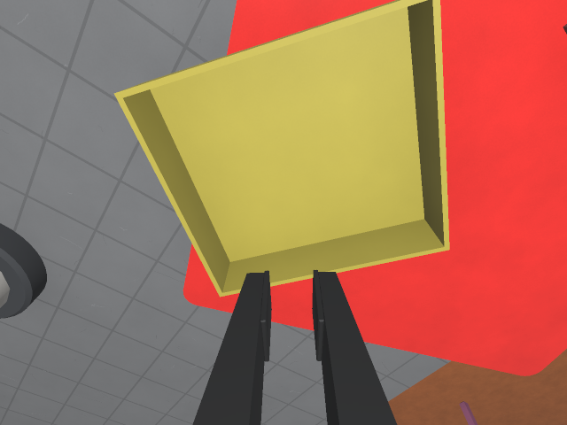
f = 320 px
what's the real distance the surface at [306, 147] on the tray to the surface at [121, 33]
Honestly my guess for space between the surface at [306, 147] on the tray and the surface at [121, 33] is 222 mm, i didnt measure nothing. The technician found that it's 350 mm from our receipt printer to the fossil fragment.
119 mm.
